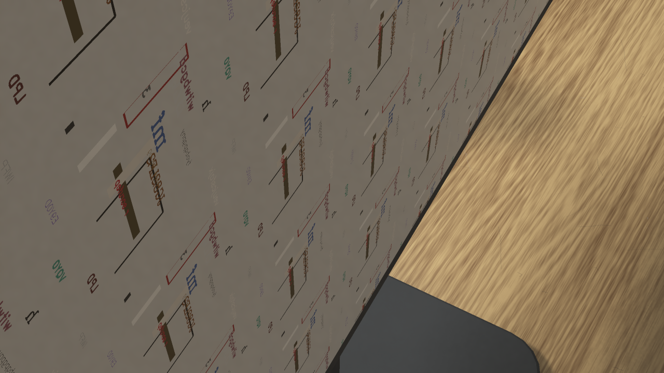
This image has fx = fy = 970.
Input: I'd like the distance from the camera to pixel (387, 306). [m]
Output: roughly 0.548 m
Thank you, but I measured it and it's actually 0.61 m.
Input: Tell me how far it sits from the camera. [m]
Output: 0.61 m
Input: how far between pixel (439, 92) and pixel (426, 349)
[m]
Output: roughly 0.212 m
